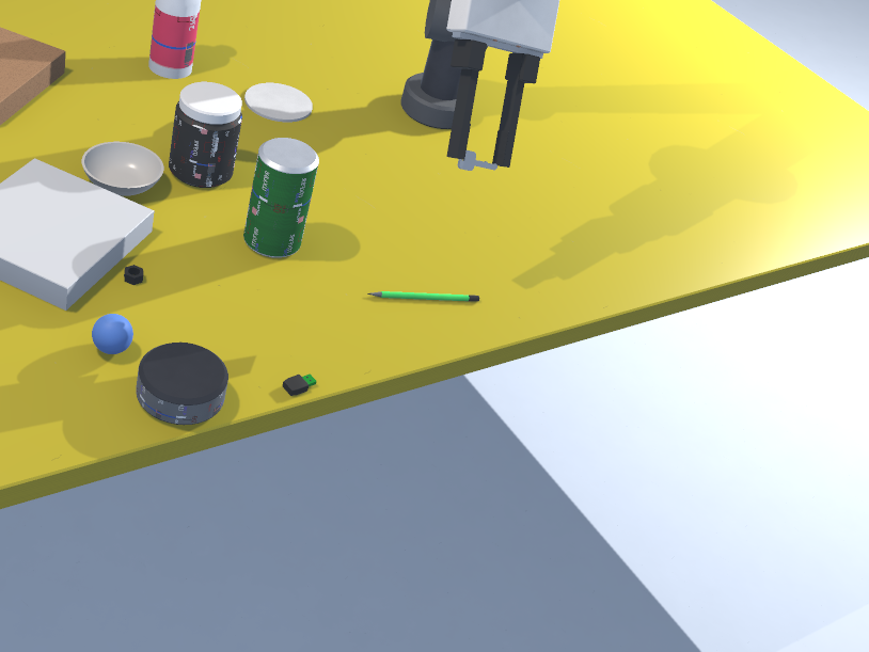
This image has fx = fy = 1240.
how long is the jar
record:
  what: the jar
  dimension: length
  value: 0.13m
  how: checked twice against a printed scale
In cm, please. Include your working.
Physical size = 13.0 cm (given)
Answer: 13.0 cm
